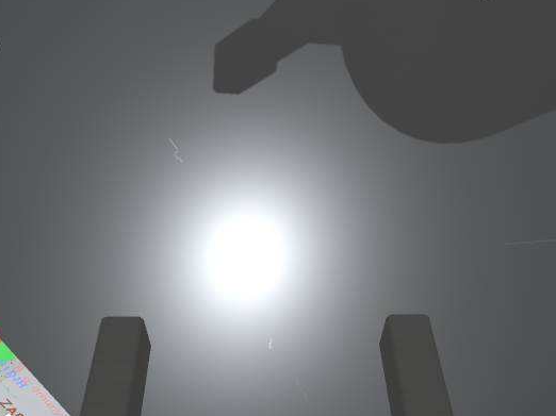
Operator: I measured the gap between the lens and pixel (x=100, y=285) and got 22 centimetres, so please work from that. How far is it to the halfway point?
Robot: That would be 11 centimetres.
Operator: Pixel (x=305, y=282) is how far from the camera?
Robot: The depth is 21.1 centimetres.
